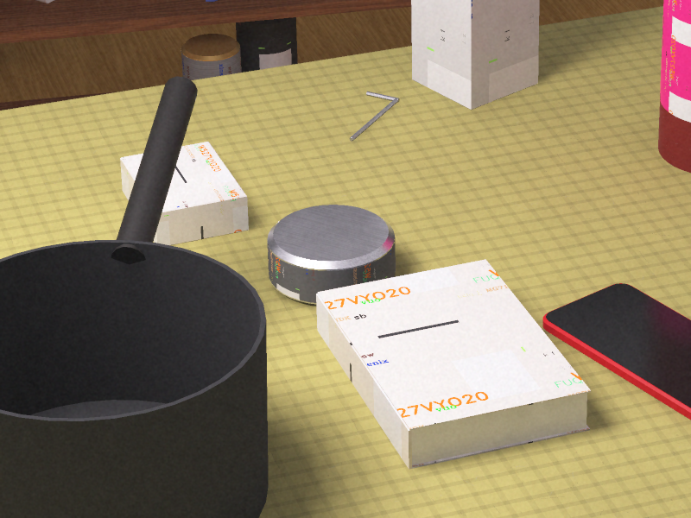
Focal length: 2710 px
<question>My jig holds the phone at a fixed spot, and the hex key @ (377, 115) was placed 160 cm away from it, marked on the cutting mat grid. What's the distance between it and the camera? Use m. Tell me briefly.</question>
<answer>No need to estimate: it's 1.6 m.</answer>
